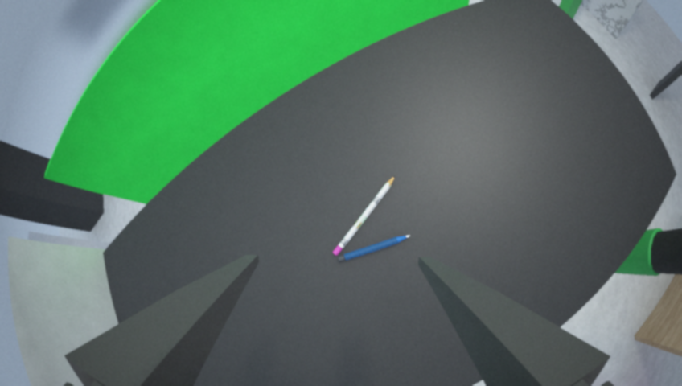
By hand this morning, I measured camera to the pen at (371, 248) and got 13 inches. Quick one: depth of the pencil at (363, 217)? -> 13.5 inches
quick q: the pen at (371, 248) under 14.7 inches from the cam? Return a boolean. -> true
